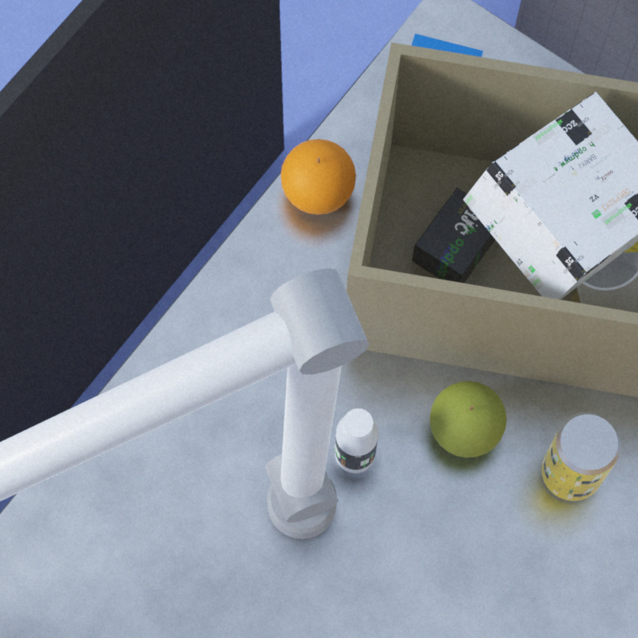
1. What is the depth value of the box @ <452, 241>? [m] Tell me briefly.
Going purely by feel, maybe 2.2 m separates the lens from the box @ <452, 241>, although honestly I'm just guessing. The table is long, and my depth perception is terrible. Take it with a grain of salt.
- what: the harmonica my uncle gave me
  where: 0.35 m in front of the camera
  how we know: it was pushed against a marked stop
The depth is 1.87 m.
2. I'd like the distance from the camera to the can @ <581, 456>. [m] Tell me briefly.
It's 1.72 m away.
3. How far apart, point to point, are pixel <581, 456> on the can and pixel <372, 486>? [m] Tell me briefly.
They're about 0.24 m apart.
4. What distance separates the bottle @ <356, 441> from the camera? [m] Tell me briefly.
It's roughly 1.74 m from the lens.
